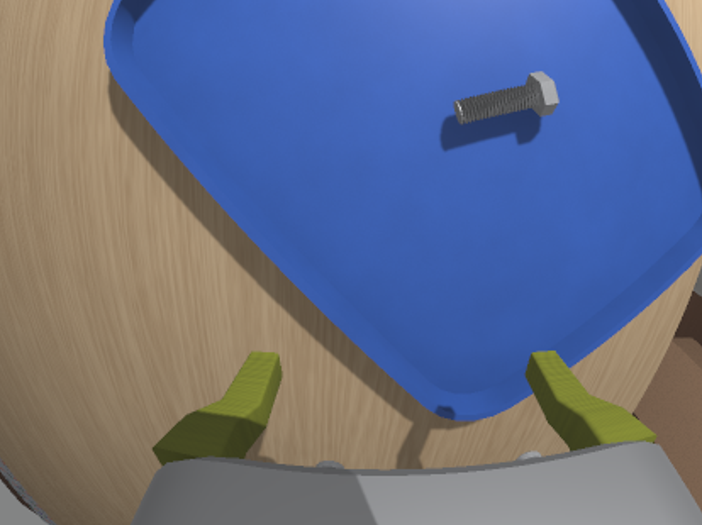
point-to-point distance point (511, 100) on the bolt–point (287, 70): 8.8 centimeters.
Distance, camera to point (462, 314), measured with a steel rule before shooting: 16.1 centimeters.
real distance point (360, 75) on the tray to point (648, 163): 14 centimeters.
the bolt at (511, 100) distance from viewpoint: 11.4 centimeters.
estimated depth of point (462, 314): 16.1 centimeters.
